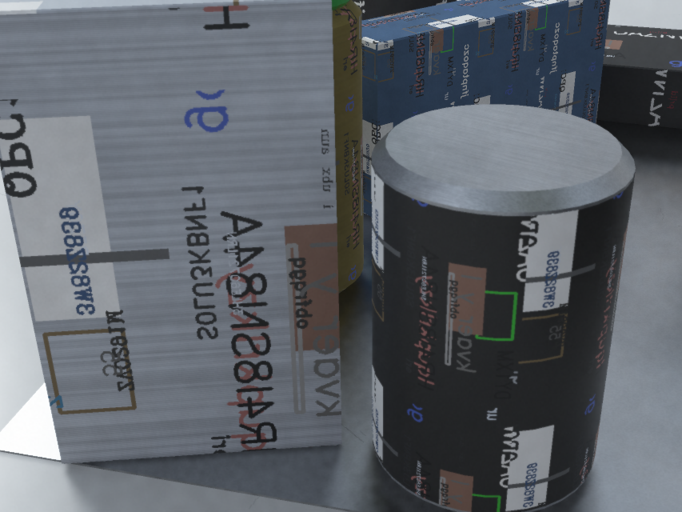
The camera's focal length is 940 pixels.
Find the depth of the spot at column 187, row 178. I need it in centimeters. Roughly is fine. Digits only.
27
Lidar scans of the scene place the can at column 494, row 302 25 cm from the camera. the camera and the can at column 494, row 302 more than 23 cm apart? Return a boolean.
true
